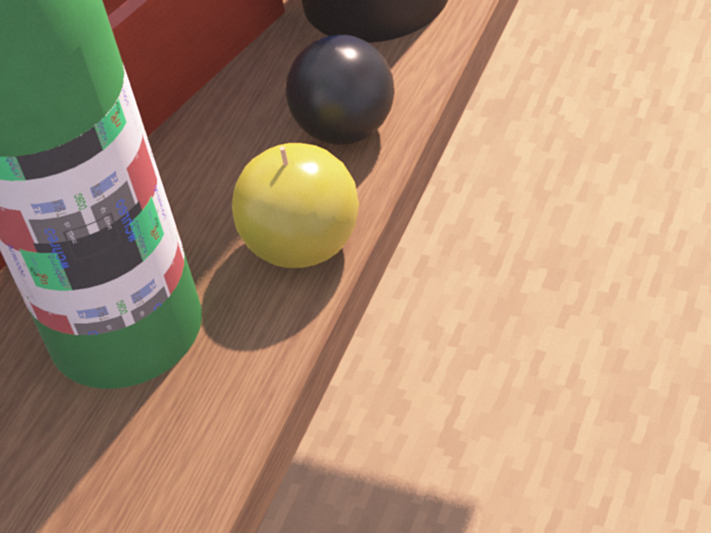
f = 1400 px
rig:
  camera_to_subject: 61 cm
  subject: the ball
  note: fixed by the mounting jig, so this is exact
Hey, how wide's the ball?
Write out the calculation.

Depth ~ 61.0 cm (as stated)
Opposite edges: (301, 128), (378, 51)
Apparent size = sqrt((378 - 301)**2 + (128 - 51)**2) = 109 px
Real size = depth * apparent size / focal length = 61.0 * 109 / 1400 = 4.7 cm
